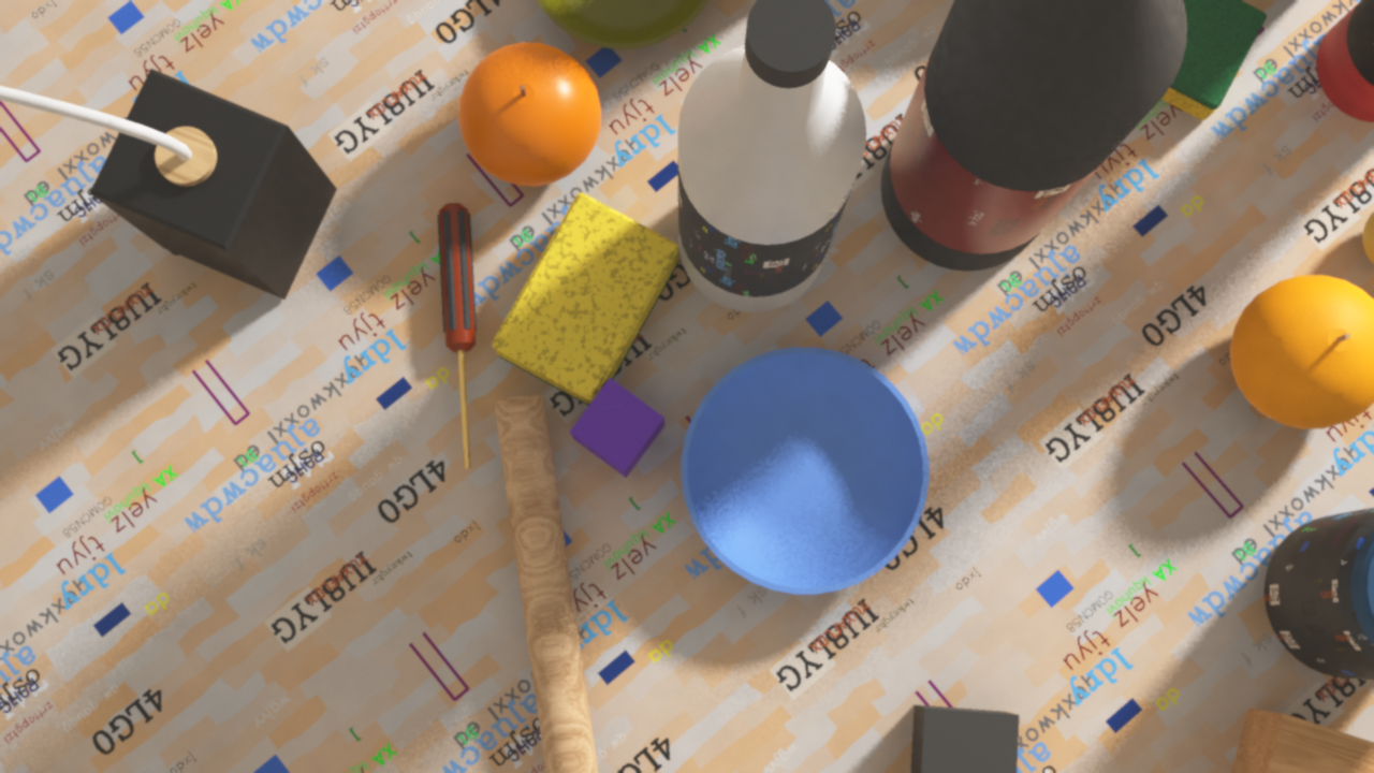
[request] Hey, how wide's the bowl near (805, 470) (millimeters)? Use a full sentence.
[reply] For the bowl near (805, 470), the width is 120 mm.
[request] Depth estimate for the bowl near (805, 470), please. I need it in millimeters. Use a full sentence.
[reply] The camera depth at the bowl near (805, 470) is 827 mm.
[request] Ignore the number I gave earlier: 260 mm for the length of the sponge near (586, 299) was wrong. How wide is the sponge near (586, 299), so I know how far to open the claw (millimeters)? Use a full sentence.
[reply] The width of the sponge near (586, 299) is 61 mm.
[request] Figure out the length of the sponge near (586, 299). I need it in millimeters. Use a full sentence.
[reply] Along its longest axis, the sponge near (586, 299) measures 91 mm.
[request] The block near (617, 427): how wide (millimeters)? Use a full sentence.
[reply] The block near (617, 427) measures 35 mm across.
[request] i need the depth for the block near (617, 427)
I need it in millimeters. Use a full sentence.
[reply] The block near (617, 427) is at a depth of 801 mm.
